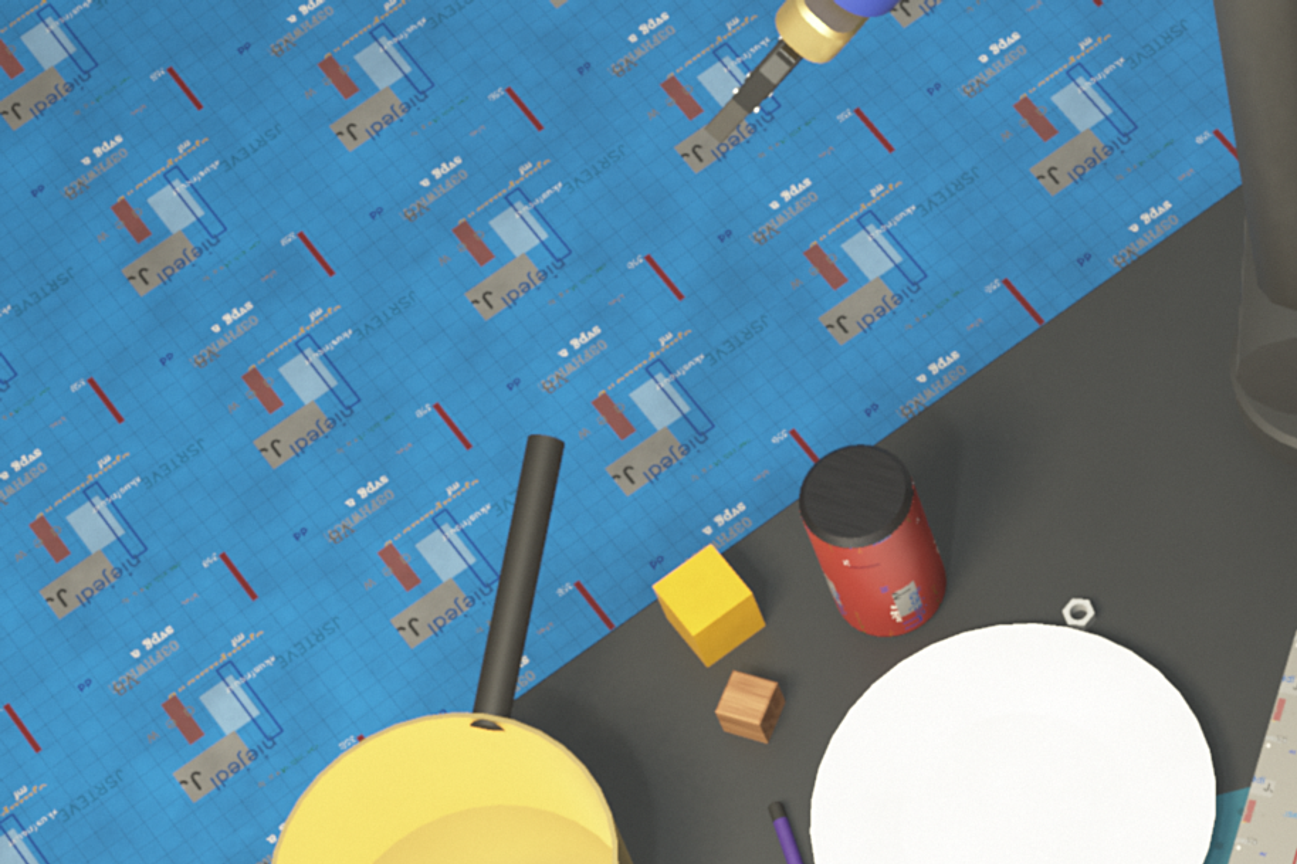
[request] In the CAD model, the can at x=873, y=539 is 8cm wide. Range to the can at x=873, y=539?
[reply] 437cm
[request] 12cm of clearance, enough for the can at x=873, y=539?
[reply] yep
